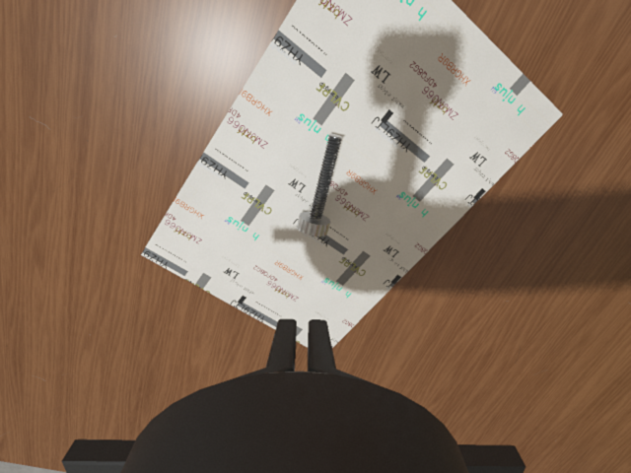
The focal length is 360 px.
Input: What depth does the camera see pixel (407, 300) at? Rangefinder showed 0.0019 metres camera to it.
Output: Roughly 0.263 metres. The 0.0019 metres figure must have the wrong number or unit.
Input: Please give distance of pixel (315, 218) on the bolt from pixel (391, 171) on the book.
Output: 0.053 metres
